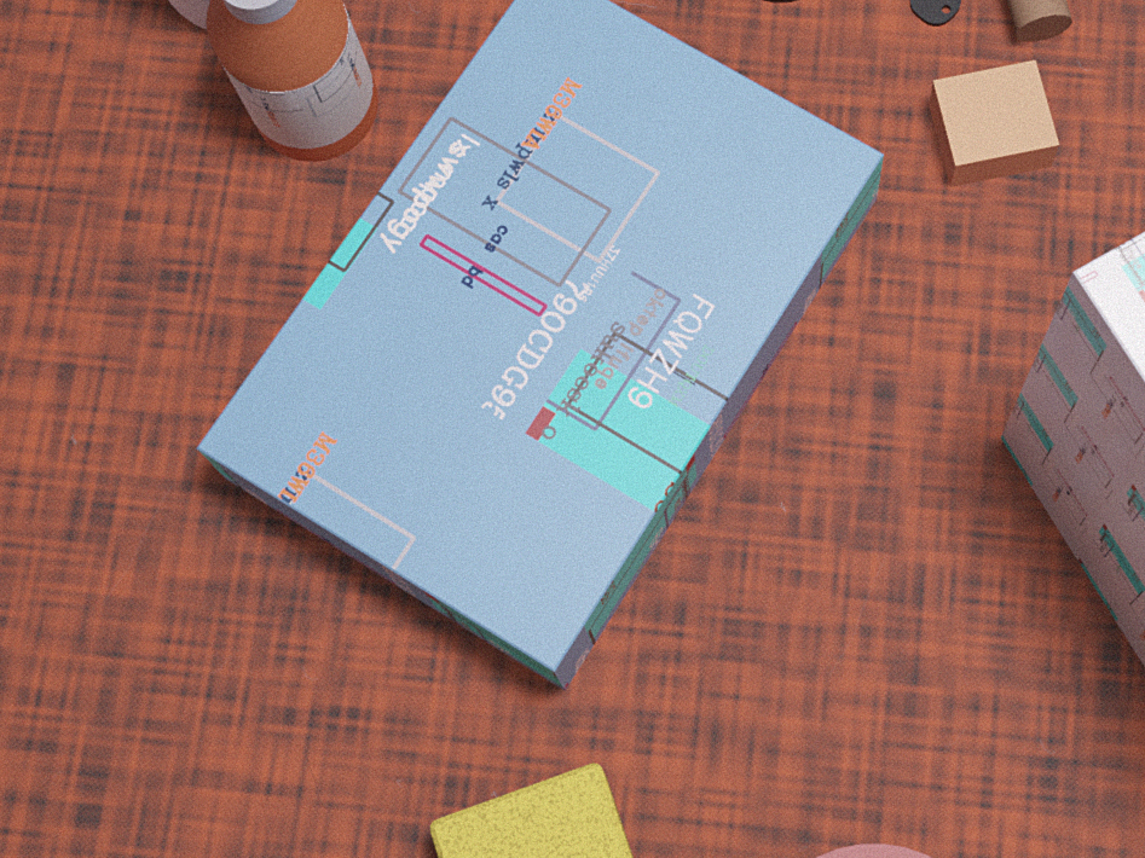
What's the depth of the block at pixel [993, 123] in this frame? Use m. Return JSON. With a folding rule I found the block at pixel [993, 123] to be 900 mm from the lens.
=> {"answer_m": 0.9}
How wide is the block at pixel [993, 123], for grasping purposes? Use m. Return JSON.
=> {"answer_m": 0.047}
